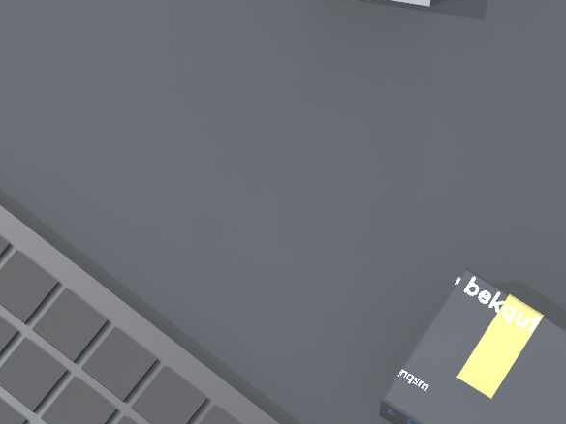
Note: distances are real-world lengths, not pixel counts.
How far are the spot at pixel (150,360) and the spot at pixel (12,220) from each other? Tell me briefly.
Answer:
~6.1 centimeters
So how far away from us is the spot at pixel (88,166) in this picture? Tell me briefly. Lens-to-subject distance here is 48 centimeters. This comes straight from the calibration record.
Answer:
Based on your figure, 48 centimeters.
